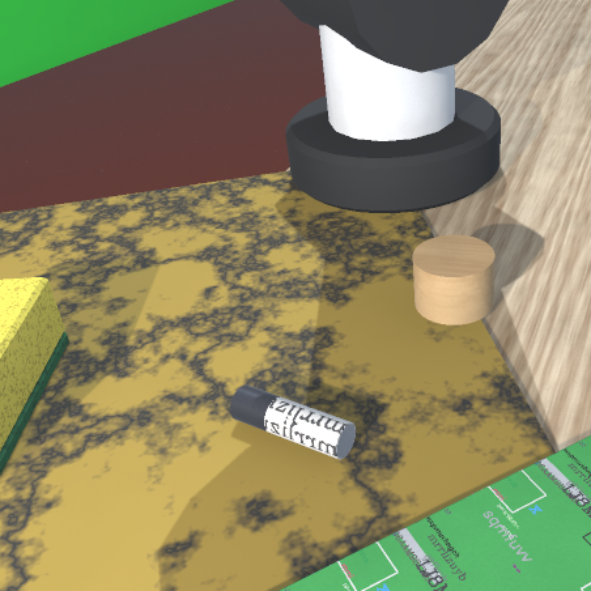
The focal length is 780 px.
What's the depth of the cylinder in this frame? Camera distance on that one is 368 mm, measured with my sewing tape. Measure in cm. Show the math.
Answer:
Depth: about 36.8 cm (from the question)
Answer: 36.8 cm
